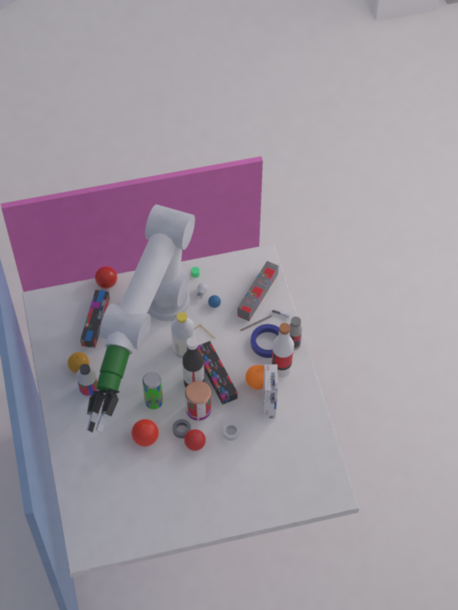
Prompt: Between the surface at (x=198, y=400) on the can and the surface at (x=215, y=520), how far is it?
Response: Roughly 0.34 m.

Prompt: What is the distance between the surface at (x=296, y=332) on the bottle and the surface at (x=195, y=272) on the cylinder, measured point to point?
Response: I'd say 0.41 m.

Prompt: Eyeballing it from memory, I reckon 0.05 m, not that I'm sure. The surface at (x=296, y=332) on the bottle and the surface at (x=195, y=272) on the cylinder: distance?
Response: About 0.41 m.

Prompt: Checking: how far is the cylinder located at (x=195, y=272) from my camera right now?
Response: 3.61 m from the camera.

